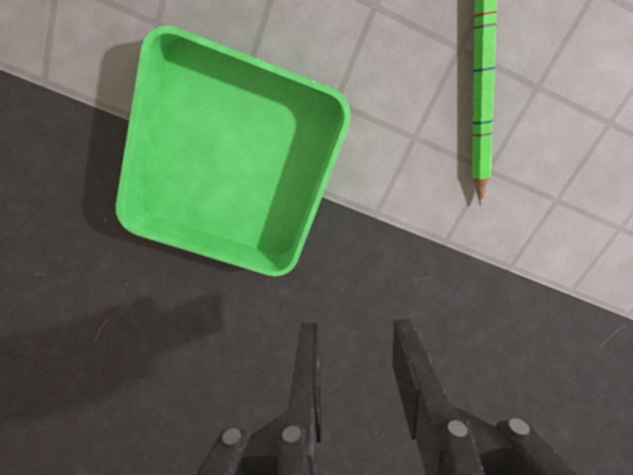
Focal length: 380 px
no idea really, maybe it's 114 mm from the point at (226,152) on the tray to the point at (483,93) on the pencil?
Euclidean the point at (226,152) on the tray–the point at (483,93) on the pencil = 126 mm
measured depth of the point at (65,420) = 265 mm
